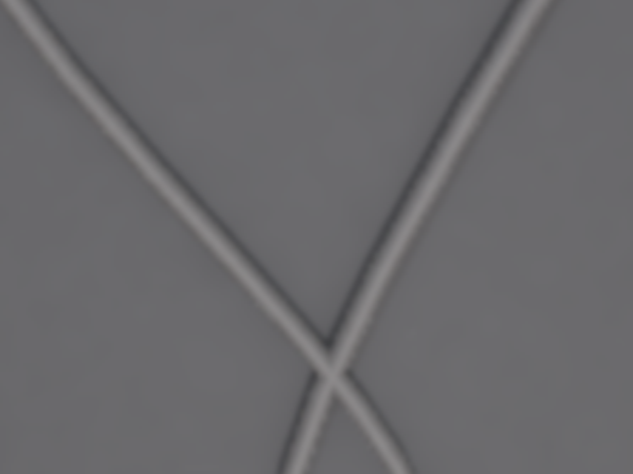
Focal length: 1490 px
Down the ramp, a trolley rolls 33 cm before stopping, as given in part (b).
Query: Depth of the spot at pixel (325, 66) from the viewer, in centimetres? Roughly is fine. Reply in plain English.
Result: Relative to the camera, the spot at pixel (325, 66) sits at a depth of 23 cm.
